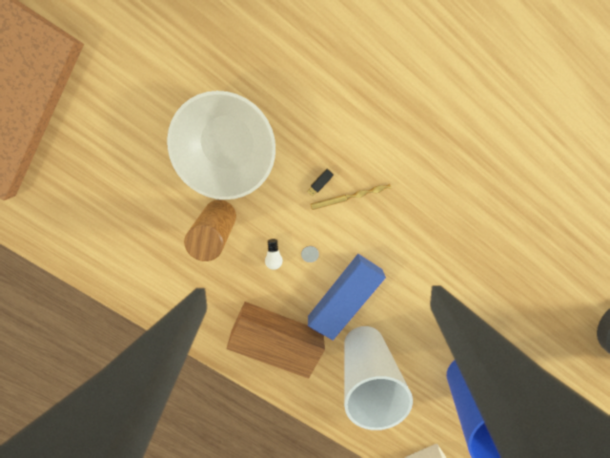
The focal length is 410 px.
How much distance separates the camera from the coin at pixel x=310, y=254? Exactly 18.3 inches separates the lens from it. 18.3 inches
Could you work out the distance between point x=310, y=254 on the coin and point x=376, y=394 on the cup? Approximately 6.9 inches
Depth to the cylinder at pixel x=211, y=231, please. Approximately 14.4 inches
